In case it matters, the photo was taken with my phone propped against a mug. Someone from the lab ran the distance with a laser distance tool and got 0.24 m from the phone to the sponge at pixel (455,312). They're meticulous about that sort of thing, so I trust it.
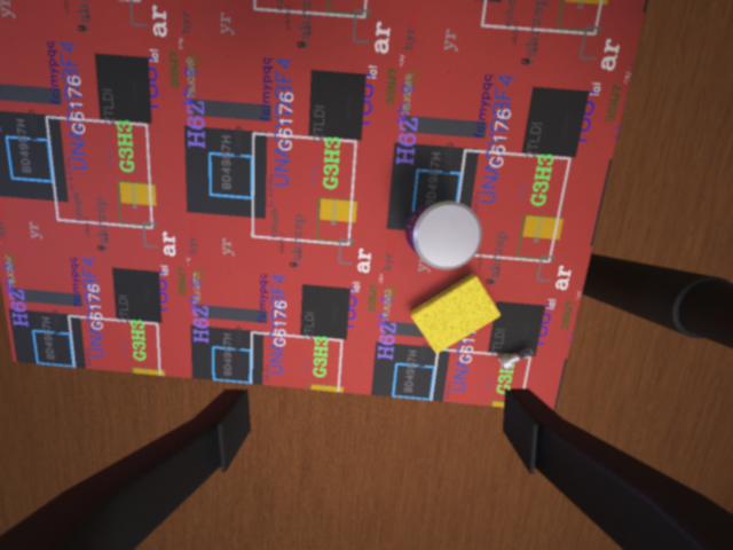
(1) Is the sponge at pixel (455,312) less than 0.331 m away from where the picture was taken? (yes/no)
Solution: Yes
